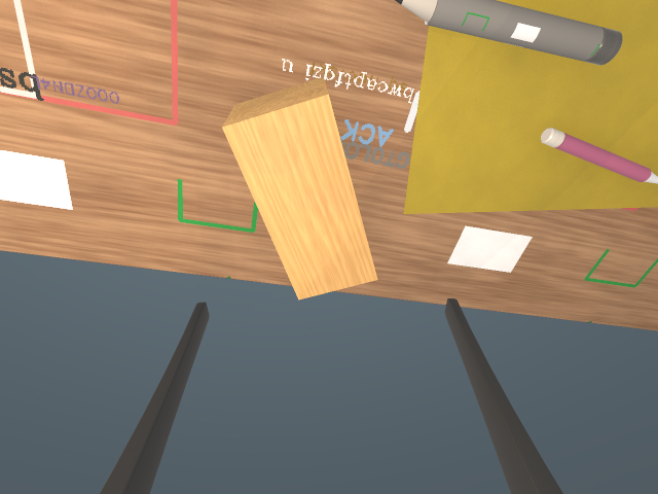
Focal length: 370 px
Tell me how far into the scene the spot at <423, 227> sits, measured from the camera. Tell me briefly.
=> About 272 mm.
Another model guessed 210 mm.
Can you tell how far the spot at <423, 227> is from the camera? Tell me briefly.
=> The depth is 272 mm.
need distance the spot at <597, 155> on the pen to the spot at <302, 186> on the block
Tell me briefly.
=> Looks like 191 mm.
